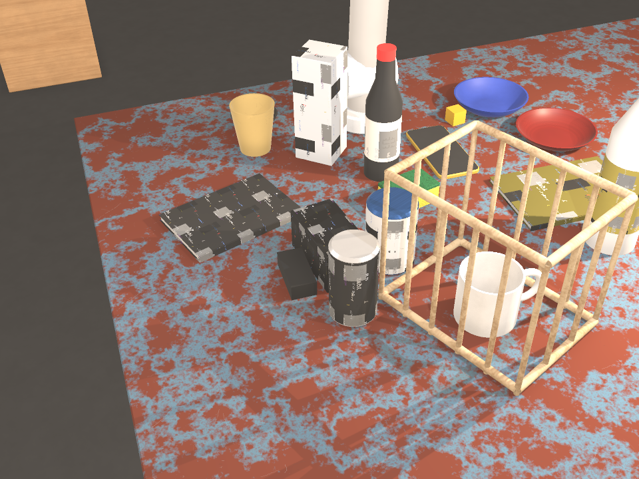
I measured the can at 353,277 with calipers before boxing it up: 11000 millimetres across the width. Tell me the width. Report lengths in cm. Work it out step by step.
11000 millimetres can't be right, so I'll go by the picture.
Distance ≈ 95.2 cm
Opposite edges: (329, 278), (378, 278)
Size in pixels = 378 - 329 = 49 px
Focal length ≈ 740 px
Physical size = distance × size in pixels / focal length = 95.2 × 49 / 740 = 6.3 cm
